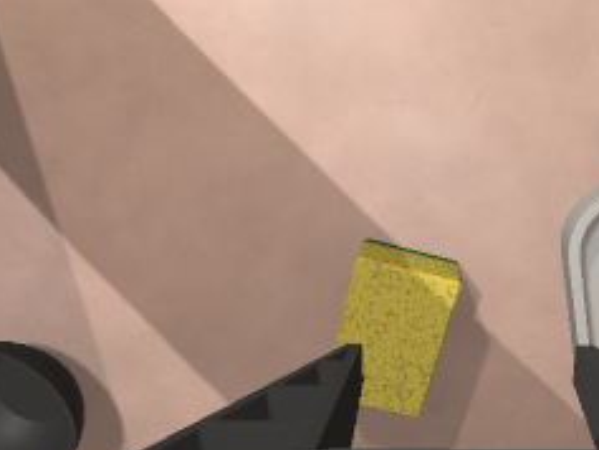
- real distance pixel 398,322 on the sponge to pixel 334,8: 18 centimeters
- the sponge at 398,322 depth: 30 centimeters
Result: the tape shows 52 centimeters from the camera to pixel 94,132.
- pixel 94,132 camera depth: 52 centimeters
